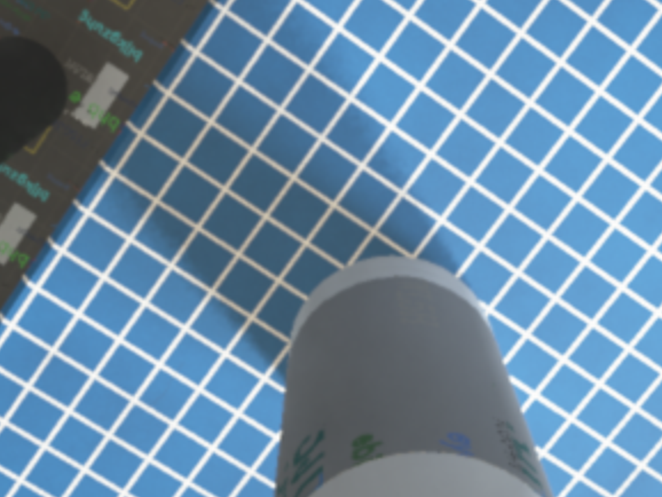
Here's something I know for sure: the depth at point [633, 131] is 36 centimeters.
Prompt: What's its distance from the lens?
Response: 36 centimeters

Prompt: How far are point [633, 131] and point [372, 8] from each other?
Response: 9.9 centimeters

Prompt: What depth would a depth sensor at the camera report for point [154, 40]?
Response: 129.2 centimeters

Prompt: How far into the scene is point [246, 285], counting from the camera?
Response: 37.8 centimeters

